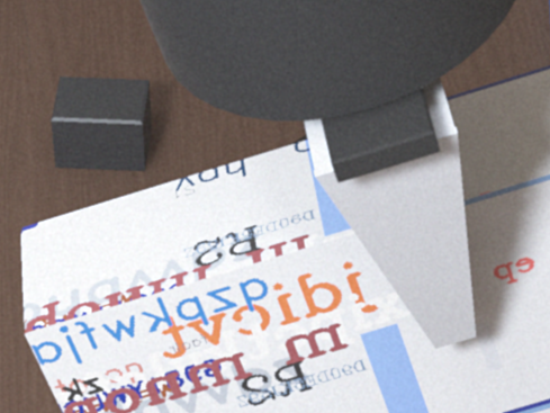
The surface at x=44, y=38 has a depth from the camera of 1013 millimetres.
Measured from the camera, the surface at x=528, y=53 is 1005 millimetres away.
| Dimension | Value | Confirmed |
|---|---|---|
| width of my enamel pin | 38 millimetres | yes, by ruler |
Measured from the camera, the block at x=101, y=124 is 937 millimetres away.
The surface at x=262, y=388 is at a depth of 550 millimetres.
